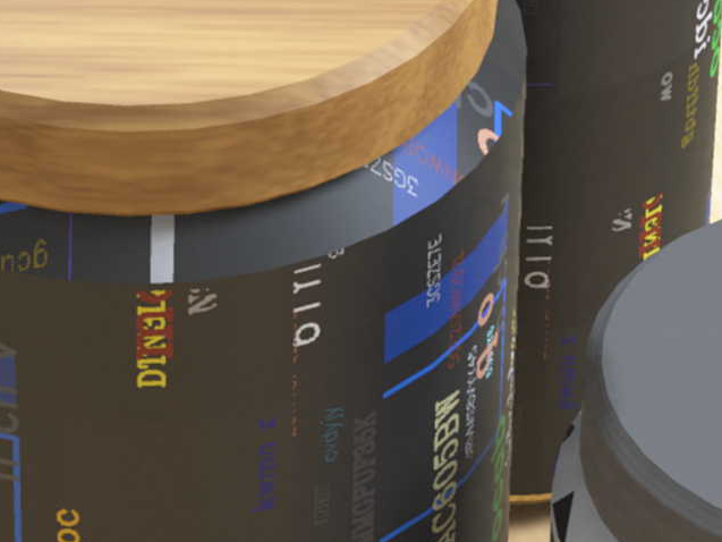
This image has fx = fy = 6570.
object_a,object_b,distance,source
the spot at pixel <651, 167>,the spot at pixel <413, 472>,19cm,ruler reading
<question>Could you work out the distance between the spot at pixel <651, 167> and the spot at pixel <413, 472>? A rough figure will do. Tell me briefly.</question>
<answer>I get 19cm.</answer>
